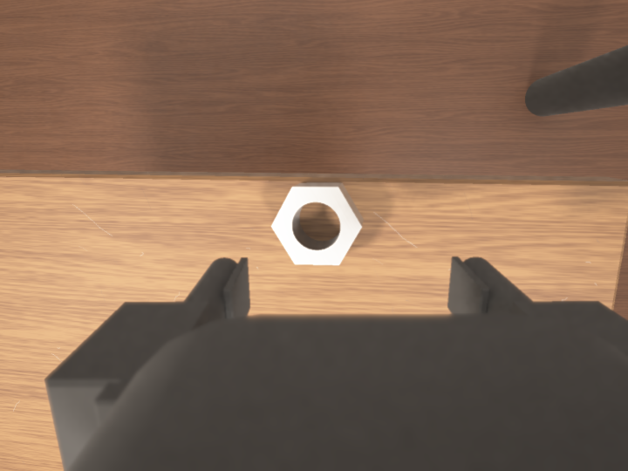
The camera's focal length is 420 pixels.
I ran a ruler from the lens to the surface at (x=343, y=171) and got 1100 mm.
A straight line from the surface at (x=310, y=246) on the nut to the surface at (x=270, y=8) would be 1012 mm long.
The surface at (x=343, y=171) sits 1100 mm from the camera.
